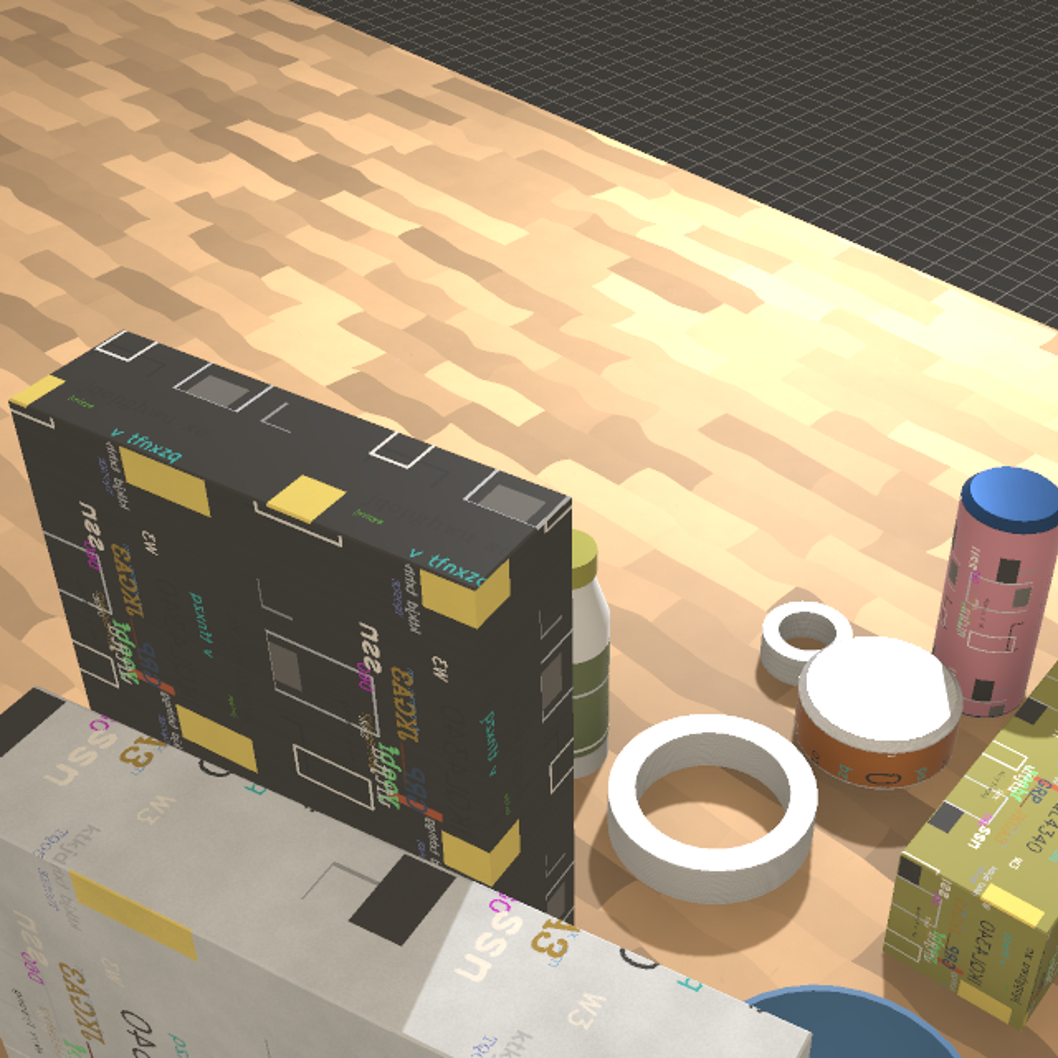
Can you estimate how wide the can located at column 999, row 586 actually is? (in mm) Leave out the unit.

51

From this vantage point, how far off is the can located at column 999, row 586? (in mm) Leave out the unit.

802

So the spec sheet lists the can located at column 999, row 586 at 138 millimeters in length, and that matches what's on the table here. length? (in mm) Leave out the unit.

138

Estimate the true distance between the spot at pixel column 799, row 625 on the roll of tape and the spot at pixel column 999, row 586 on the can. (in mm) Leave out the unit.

140

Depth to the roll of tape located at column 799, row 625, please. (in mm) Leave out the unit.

907

